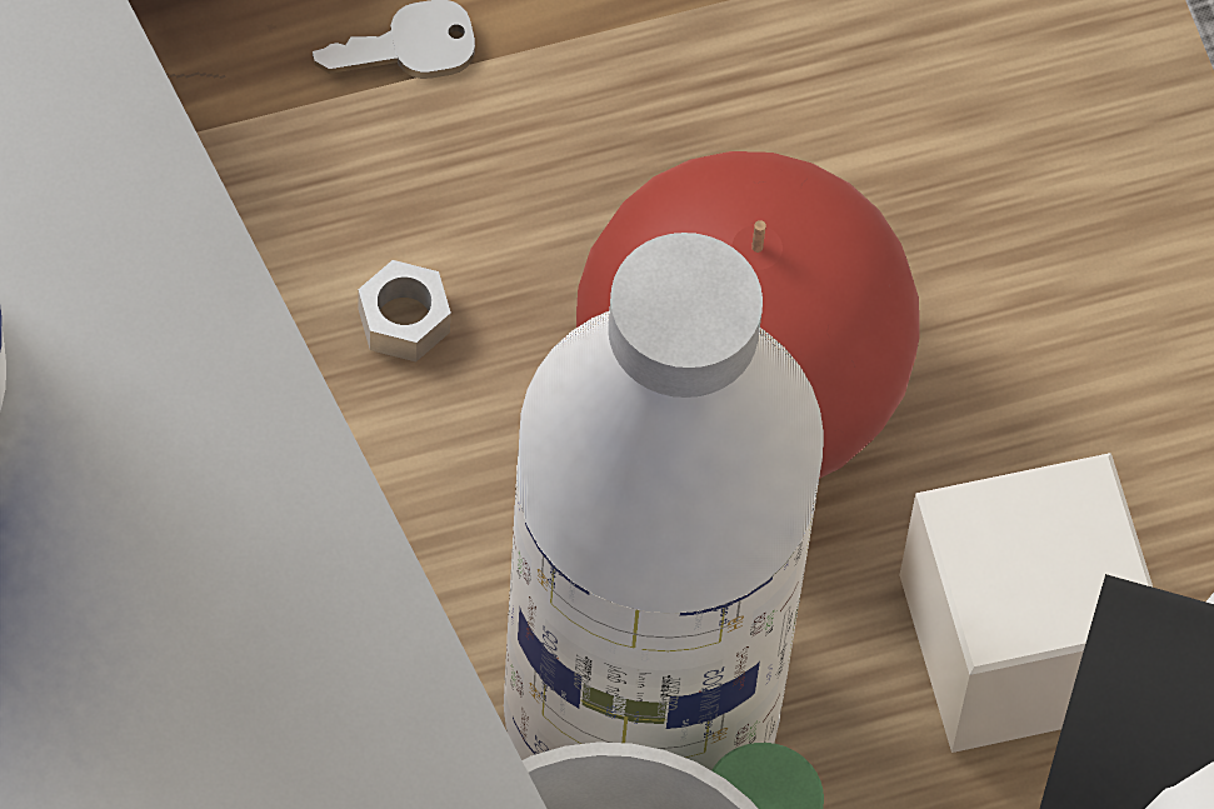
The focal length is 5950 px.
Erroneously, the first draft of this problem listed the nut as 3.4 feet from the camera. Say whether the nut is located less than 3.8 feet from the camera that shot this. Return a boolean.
false
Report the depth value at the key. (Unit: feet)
Along the camera's viewing axis, the key is 4.6 feet out.
